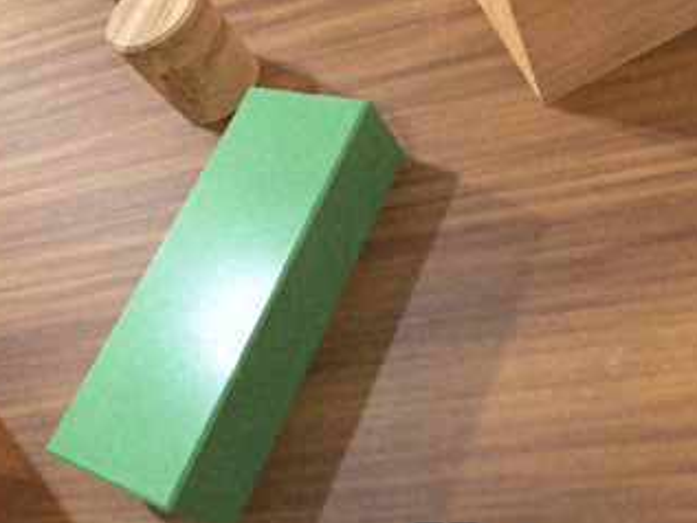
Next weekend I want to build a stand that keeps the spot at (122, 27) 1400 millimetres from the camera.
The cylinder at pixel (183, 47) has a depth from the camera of 165 millimetres.
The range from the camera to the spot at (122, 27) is 169 millimetres.
